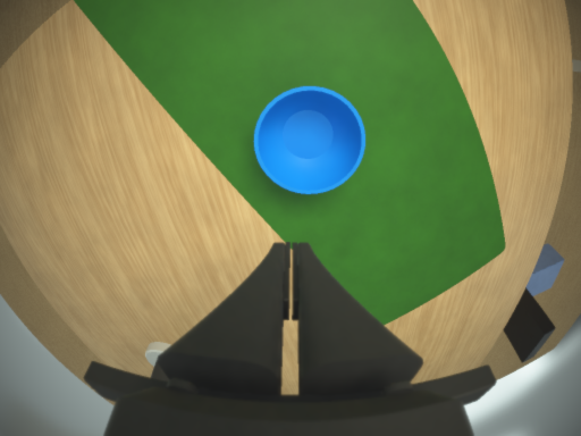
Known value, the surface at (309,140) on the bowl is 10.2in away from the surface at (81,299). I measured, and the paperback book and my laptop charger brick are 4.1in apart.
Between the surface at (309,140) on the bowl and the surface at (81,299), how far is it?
10.2in
